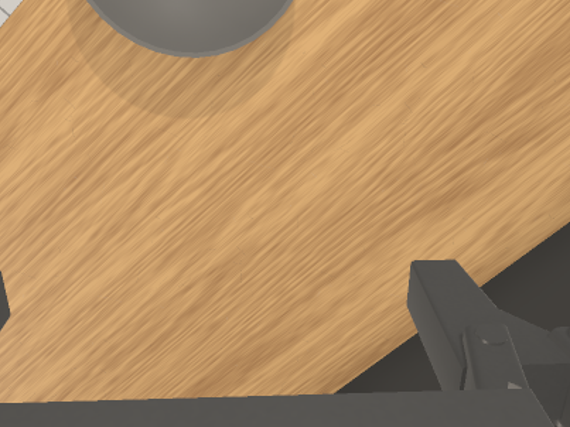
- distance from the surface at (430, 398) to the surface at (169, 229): 38.4 cm.
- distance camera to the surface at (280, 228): 42.6 cm.
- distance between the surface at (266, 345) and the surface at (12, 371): 21.3 cm.
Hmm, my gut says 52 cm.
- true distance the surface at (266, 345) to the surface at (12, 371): 21.3 cm.
